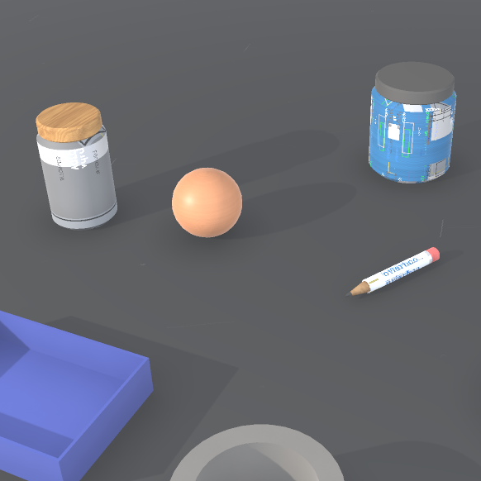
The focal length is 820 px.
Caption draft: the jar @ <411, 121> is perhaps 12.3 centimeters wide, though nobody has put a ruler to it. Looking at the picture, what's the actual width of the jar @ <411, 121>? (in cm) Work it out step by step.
Distance ≈ 85.4 cm
Edges: (370, 120), (453, 124)
Span in the image = √((453 − 370)² + (124 − 120)²) = 83 px
True span = distance × span in the image / focal length = 85.4 × 83 / 820 = 8.6 cm
